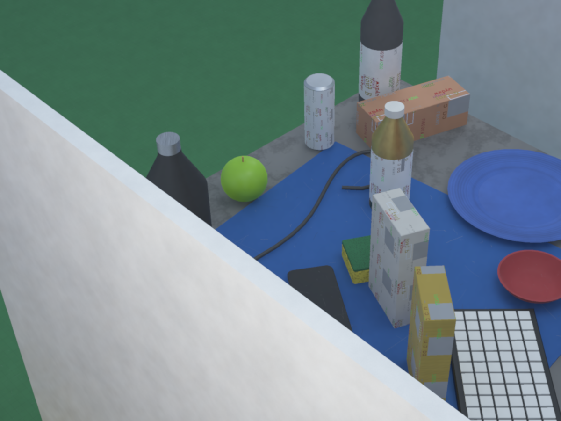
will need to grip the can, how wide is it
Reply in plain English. Something like 5.2 cm.
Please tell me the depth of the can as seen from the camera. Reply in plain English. I'd estimate 160.6 cm.
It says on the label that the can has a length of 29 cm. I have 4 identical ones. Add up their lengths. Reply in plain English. That comes to 116 cm.
